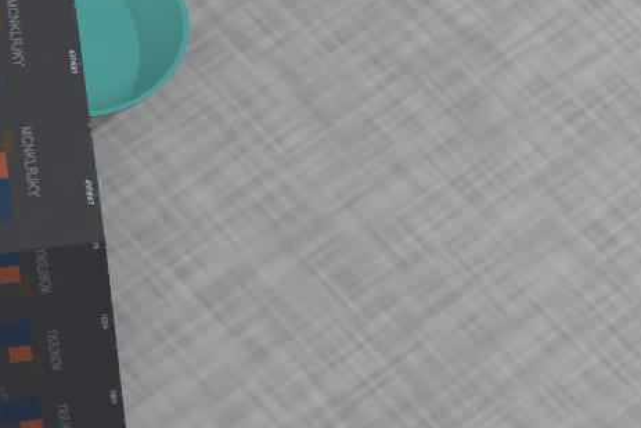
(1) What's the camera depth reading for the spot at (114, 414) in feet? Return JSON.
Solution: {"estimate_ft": 5.3}
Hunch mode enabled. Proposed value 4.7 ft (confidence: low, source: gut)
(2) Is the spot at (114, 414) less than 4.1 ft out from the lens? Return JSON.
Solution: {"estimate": false}
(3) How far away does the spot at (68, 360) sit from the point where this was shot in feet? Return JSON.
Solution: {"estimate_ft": 5.2}
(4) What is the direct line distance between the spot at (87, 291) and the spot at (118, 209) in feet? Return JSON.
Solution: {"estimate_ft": 0.7}
